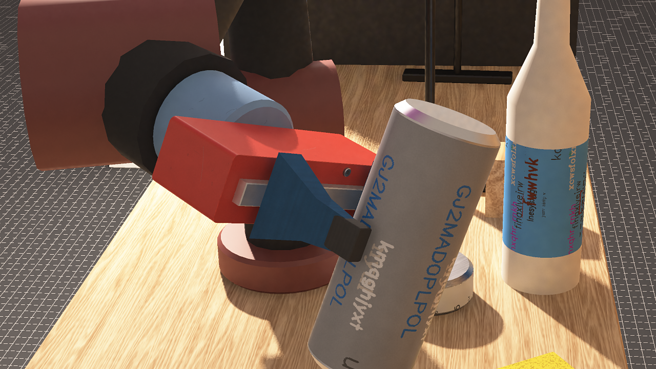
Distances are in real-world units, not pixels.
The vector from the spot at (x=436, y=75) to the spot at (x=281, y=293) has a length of 65 cm.
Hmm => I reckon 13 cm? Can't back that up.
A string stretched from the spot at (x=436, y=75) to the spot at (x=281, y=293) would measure 65 cm.
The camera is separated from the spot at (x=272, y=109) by 61 cm.
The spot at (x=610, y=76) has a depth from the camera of 355 cm.
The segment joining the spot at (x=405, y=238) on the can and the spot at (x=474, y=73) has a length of 117 cm.
